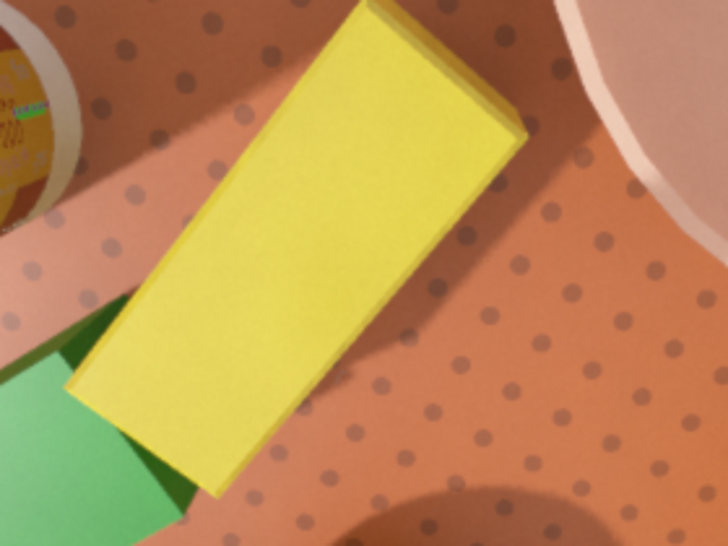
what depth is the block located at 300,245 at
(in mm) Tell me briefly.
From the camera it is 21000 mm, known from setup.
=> 21000 mm can't be right. It looks like about 172 mm.
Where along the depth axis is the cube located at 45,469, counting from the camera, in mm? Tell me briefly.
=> I'd estimate 196 mm.
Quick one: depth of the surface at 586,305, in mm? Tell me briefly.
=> 218 mm, roughly.
